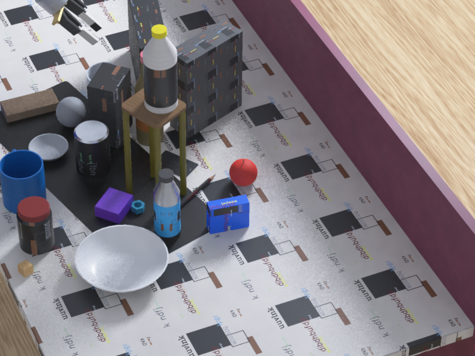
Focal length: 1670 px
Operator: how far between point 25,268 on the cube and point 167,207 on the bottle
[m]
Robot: Approximately 0.31 m.
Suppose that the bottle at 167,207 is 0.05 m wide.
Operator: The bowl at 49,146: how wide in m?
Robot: Approximately 0.08 m.
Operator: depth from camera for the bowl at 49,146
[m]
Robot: Approximately 3.45 m.
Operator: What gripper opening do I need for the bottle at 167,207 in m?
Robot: 0.05 m.
